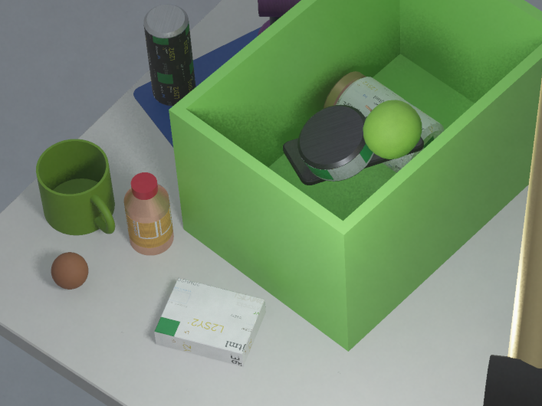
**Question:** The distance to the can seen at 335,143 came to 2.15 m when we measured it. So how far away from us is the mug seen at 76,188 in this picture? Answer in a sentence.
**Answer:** It's 2.27 m away.

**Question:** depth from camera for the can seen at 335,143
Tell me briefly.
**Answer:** Depth: 2.15 m.

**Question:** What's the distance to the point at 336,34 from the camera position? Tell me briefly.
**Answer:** 2.24 m.

